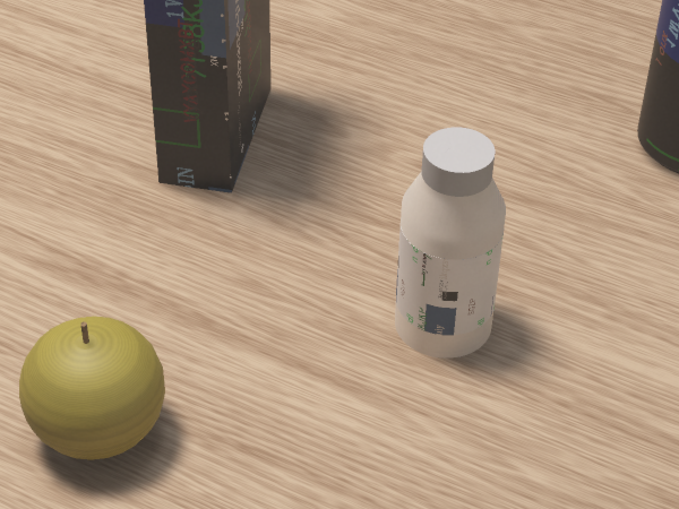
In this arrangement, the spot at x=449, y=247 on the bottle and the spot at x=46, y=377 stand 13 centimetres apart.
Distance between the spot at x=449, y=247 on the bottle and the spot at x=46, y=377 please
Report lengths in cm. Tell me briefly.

No need to estimate: it's 13 centimetres.

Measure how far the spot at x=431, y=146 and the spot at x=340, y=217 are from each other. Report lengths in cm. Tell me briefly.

9.7 centimetres

